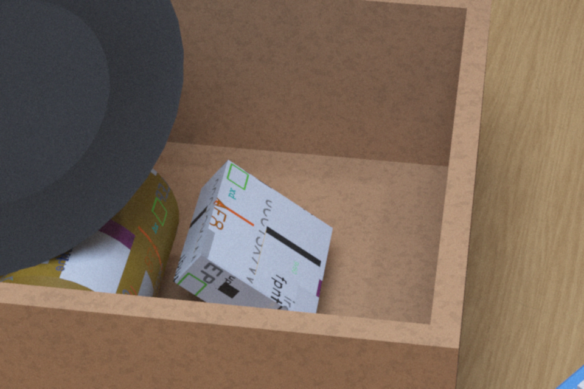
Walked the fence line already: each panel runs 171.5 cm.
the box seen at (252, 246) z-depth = 89.3 cm.
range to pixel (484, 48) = 92.3 cm.
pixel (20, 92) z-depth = 87.8 cm.
